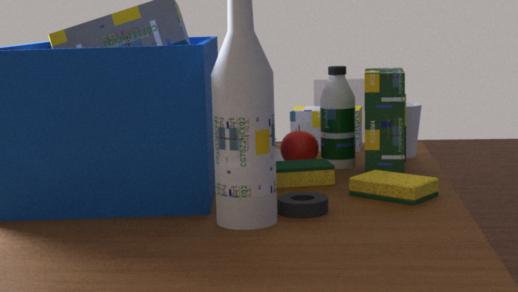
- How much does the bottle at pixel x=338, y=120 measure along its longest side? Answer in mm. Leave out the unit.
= 169
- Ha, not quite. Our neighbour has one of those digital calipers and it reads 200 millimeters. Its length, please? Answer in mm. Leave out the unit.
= 200
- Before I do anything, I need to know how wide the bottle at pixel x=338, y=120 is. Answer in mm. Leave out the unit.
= 68
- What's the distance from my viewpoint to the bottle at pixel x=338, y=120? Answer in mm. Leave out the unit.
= 1476
